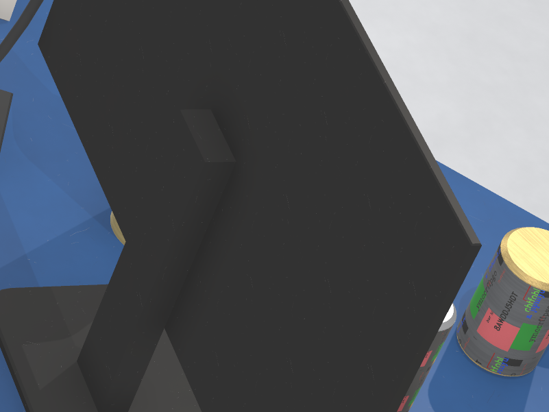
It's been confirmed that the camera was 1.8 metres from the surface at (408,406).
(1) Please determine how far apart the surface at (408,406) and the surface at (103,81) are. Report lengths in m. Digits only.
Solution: 0.25
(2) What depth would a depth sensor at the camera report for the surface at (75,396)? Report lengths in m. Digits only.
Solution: 1.75
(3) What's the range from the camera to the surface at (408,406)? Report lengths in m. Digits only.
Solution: 1.8
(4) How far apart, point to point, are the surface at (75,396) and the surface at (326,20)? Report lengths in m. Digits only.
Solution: 0.31
